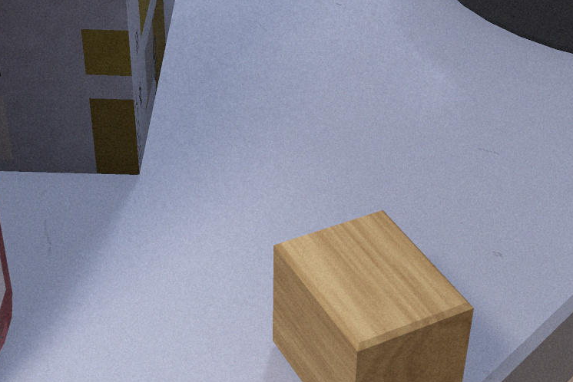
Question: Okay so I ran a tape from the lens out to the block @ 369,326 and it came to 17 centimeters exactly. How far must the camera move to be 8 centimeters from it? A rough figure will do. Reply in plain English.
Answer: Going by the figure you gave, it's 9 centimeters.

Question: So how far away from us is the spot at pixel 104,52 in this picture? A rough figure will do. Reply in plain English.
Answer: The depth is 22 centimeters.

